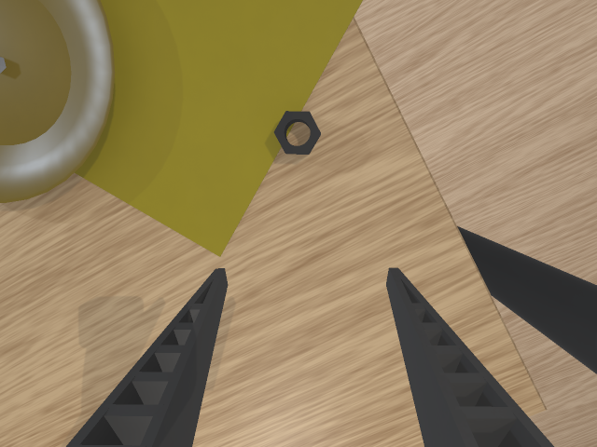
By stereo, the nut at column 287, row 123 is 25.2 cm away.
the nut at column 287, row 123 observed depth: 25.2 cm
